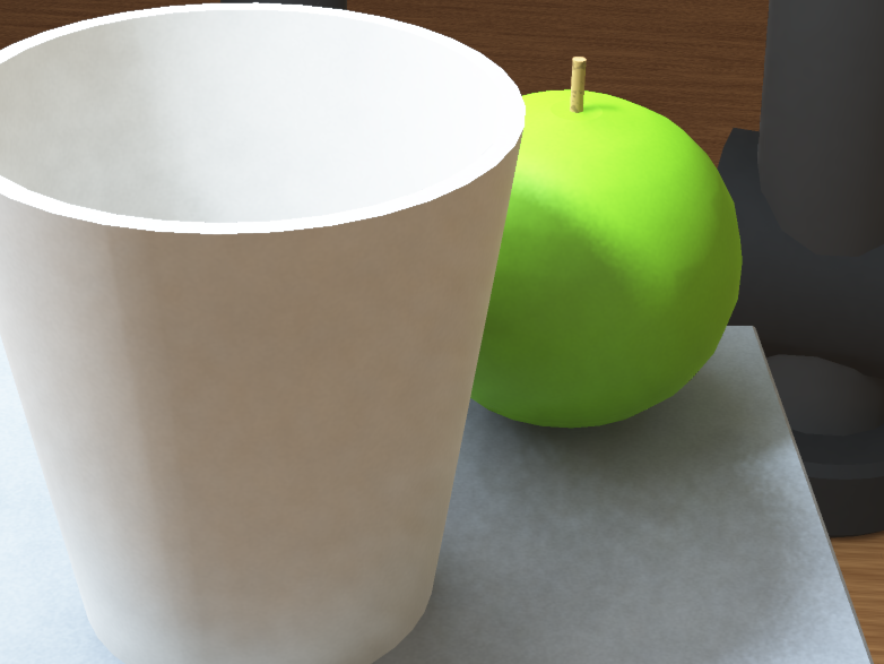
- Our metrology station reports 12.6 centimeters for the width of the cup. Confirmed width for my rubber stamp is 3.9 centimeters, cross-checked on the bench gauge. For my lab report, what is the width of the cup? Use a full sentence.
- The width of the cup is 12.6 centimeters.
